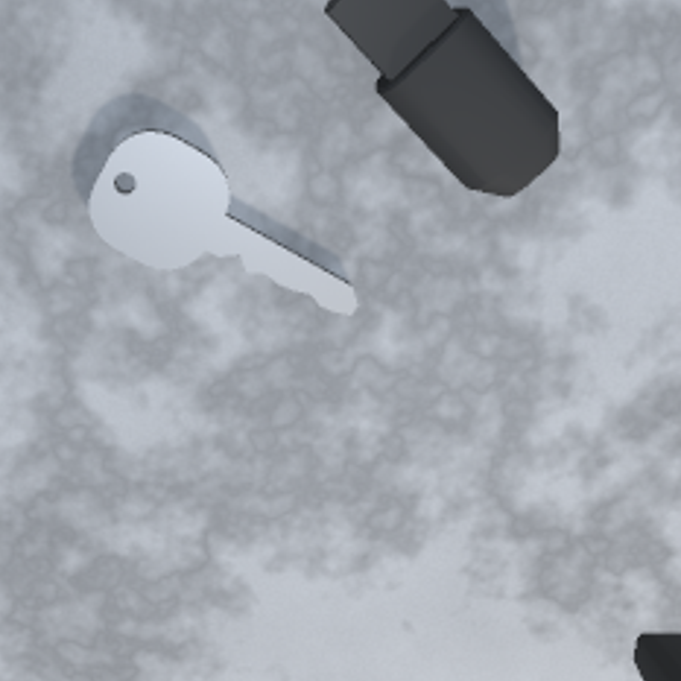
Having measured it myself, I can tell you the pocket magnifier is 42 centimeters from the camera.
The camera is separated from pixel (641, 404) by 20 centimeters.
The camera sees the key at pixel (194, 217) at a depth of 17 centimeters.
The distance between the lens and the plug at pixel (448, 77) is 16 centimeters.
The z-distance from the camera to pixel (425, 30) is 16 centimeters.
